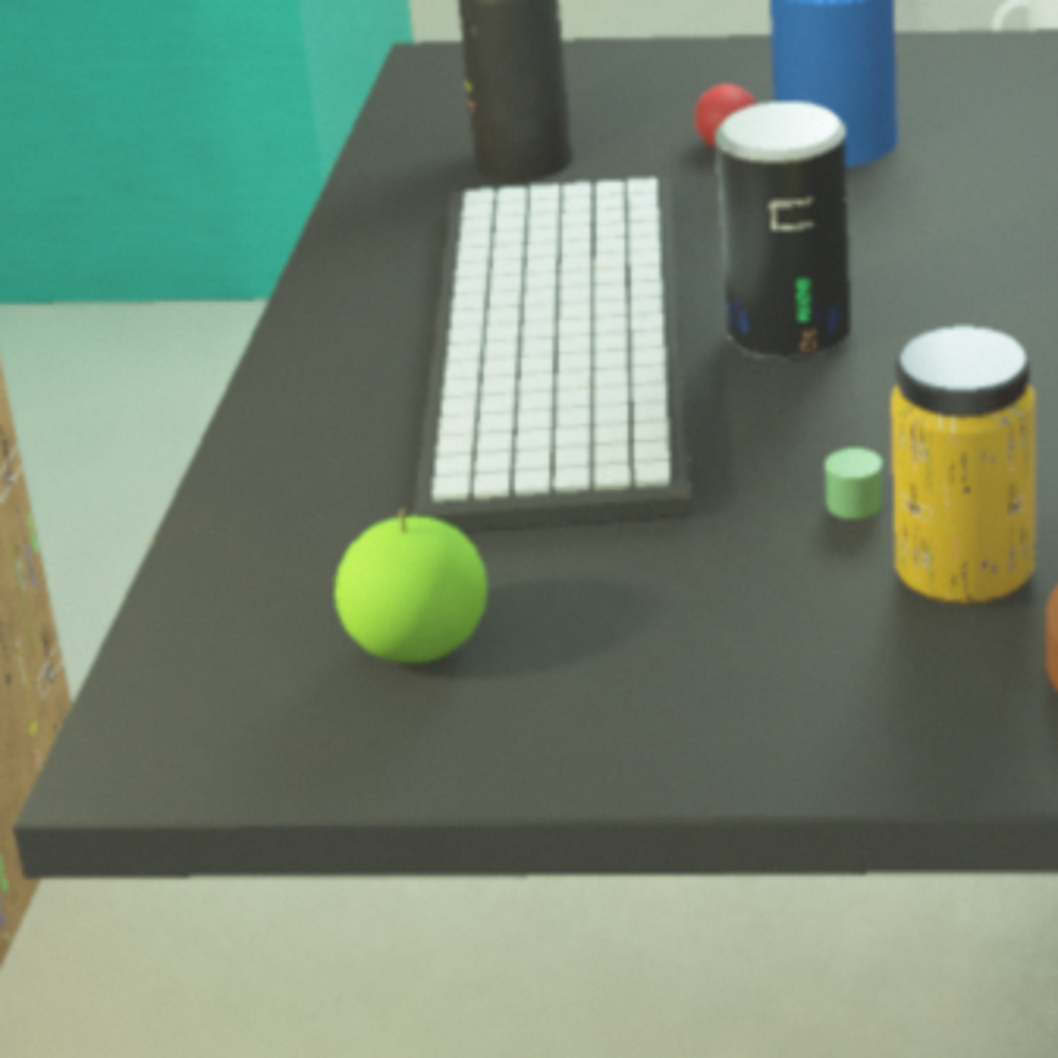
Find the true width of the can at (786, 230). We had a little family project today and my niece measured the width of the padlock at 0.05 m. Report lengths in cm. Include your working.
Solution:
Depth: about 133.5 cm
Edges: (725, 235), (847, 228)
Size in pixels = sqrt((847 - 725)^2 + (235 - 228)^2) = 122 px
Focal length: about 2600 px
Actual size = depth * size in pixels / focal length = 133.5 * 122 / 2600 = 6.3 cm
